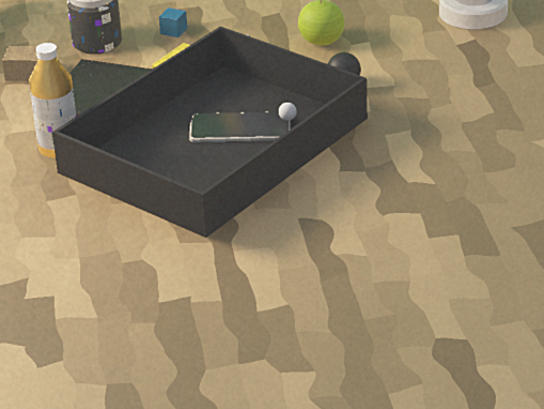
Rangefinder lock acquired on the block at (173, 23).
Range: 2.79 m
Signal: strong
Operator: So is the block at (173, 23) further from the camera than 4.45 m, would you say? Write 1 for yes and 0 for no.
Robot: 0
